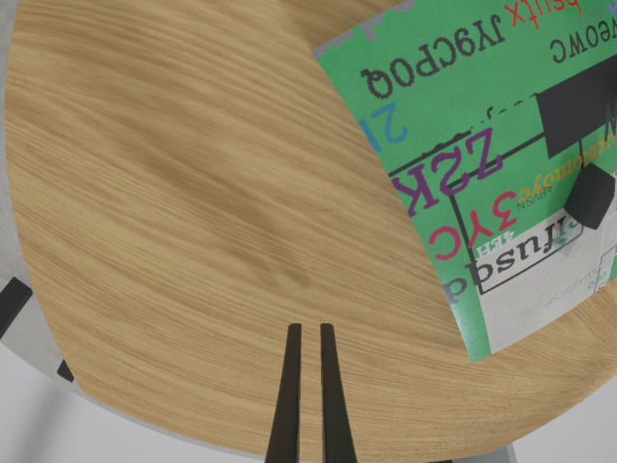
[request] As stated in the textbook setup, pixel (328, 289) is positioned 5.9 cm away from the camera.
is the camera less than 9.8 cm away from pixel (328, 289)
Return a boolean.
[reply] true
